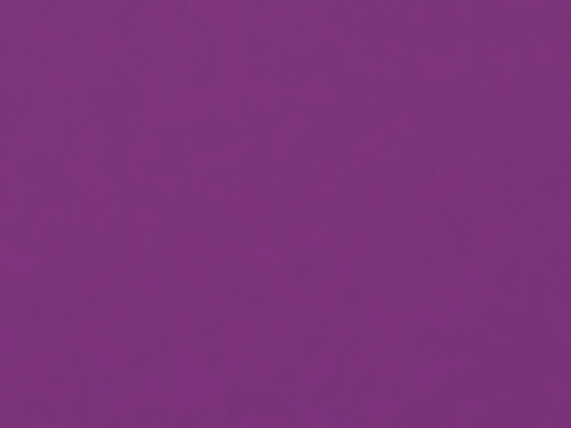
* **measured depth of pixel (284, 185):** 730 mm
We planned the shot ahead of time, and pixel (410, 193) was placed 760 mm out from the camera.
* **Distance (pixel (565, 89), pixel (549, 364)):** 107 mm
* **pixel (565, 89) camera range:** 784 mm
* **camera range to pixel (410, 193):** 760 mm
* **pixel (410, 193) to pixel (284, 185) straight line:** 53 mm
